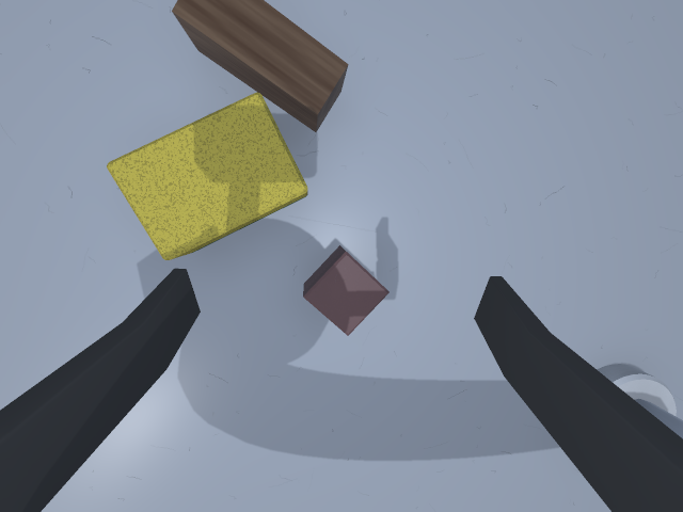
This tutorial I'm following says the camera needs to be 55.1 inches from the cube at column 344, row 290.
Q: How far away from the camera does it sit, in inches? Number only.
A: 7.2
